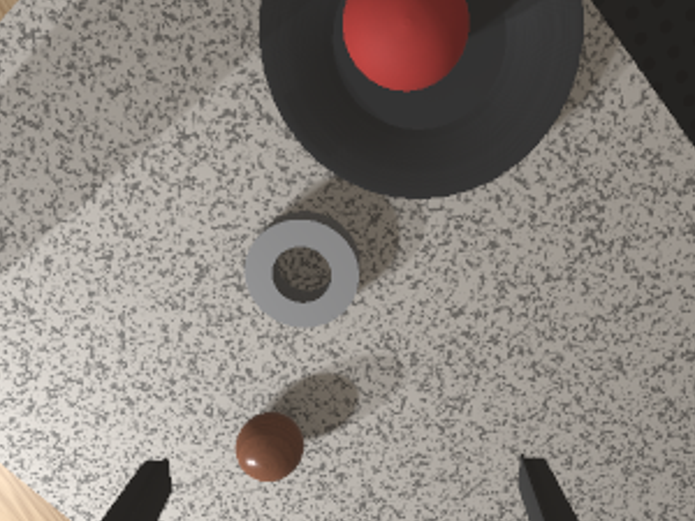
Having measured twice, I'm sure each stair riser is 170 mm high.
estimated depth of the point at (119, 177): 346 mm
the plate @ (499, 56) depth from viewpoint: 309 mm
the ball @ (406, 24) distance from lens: 254 mm
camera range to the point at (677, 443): 373 mm
